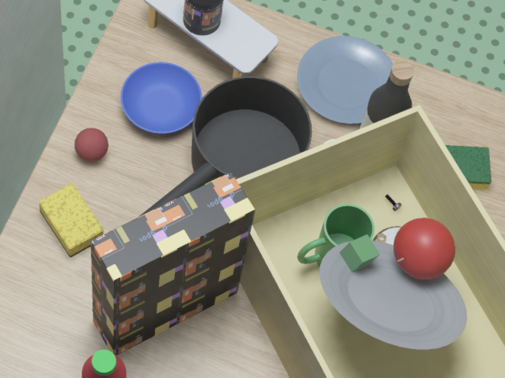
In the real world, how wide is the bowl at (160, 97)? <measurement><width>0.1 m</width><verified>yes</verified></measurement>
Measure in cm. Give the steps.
Real size ~ 10.0 cm (your figure)
So the width is 10.0 cm.
